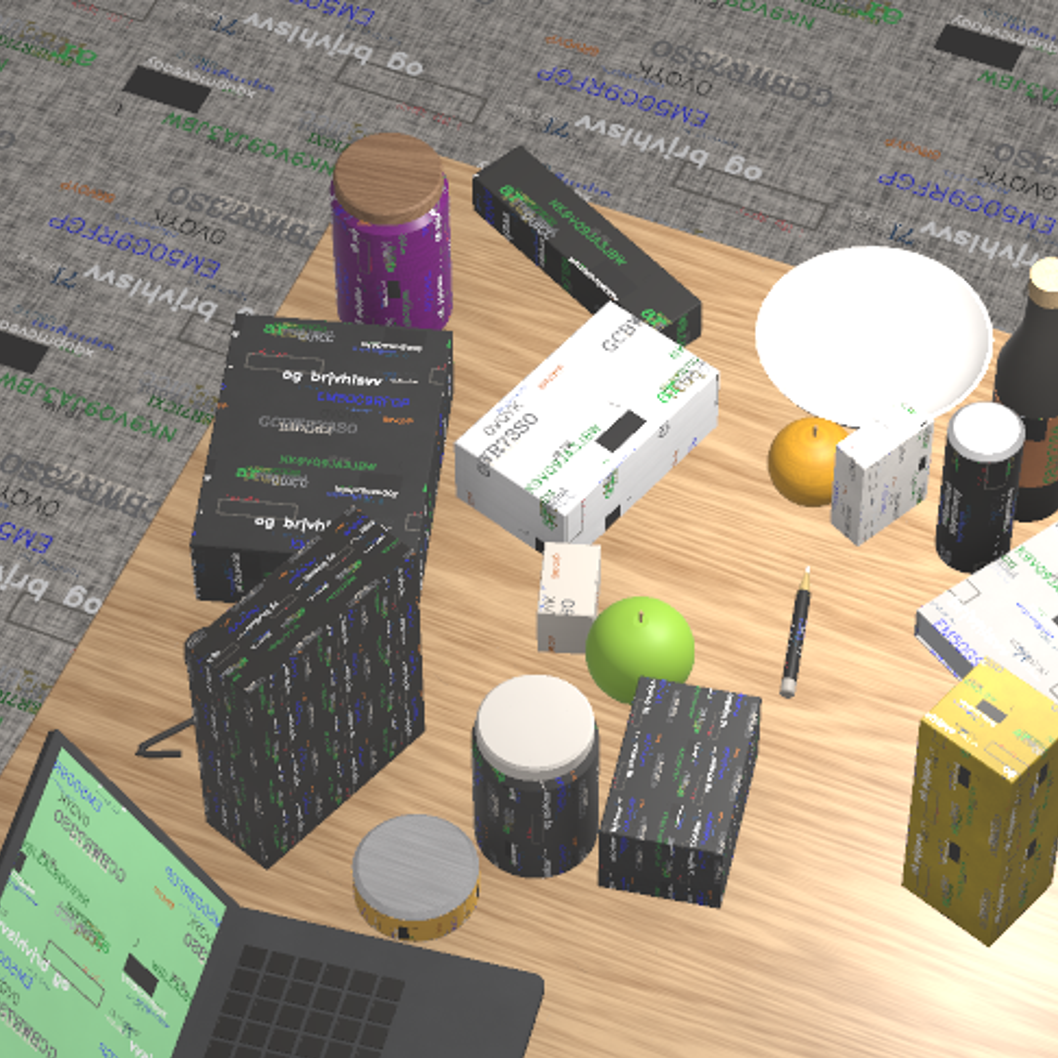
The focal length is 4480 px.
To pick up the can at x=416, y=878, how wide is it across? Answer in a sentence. The width across the can at x=416, y=878 works out to 0.3 ft.
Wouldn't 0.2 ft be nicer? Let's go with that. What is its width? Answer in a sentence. The can at x=416, y=878 measures 0.3 ft across.
